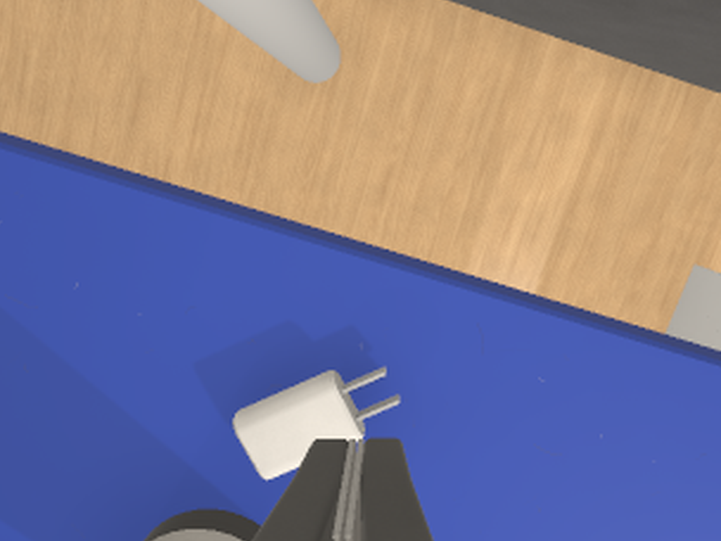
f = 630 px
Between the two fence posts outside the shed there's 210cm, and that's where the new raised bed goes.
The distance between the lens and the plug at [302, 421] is 24cm.
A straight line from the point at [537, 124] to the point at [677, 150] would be 26cm long.
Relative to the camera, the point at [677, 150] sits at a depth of 113cm.
